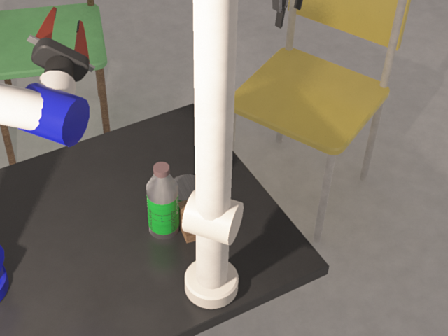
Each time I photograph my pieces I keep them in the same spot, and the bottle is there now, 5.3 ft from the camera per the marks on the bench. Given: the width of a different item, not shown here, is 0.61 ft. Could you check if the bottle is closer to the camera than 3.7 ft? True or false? False.
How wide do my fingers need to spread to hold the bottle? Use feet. 0.2 ft.
